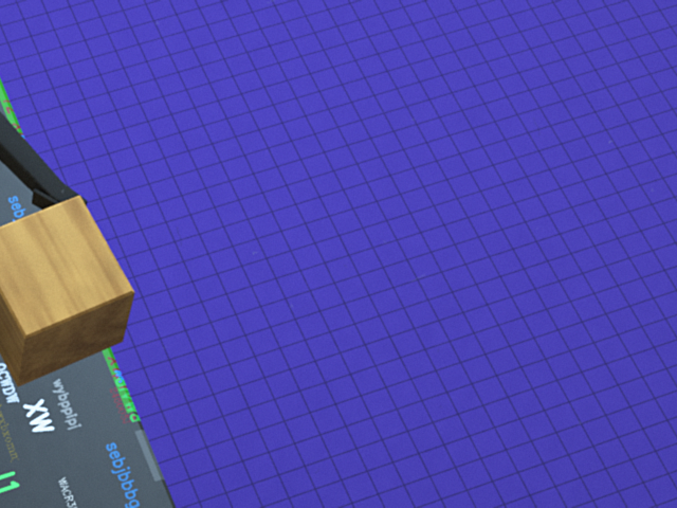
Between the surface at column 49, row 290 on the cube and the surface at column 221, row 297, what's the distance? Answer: 104.5 cm
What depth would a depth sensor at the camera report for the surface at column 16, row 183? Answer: 127.8 cm
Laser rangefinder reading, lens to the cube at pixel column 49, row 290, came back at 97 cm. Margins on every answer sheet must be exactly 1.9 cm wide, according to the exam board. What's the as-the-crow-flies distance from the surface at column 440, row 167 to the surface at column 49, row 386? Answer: 97.2 cm
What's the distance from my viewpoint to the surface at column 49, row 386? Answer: 119.5 cm
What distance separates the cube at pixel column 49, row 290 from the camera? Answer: 97 cm
